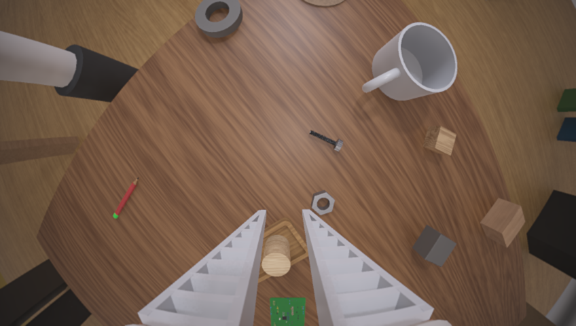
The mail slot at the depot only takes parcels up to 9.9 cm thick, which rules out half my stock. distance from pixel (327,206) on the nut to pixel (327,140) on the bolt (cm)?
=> 8.3 cm
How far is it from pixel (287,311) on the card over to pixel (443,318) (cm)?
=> 32.9 cm
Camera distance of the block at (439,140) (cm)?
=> 25.8 cm
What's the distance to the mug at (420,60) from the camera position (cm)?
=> 26.6 cm
